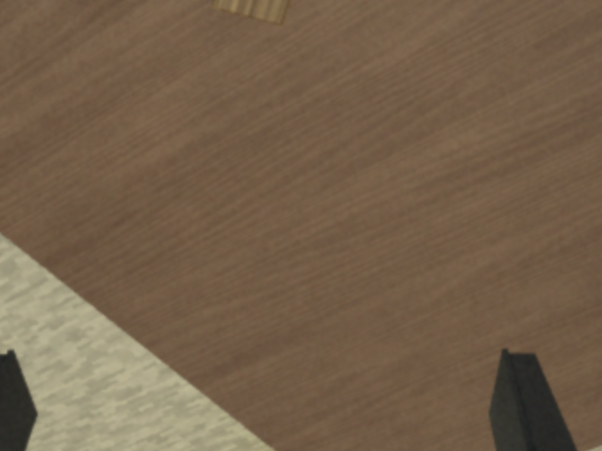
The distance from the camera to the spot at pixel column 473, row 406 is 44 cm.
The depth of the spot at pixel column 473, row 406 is 44 cm.
